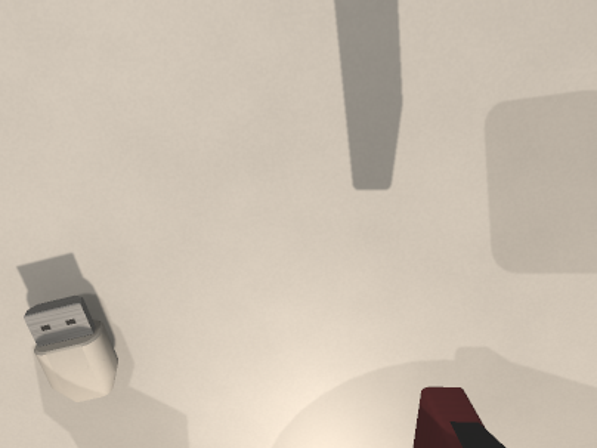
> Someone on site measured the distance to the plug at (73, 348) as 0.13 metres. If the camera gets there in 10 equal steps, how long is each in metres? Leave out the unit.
0.013
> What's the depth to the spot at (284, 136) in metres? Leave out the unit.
0.125
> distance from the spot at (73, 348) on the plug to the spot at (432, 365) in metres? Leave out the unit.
0.087
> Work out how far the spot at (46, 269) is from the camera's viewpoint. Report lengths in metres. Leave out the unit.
0.132
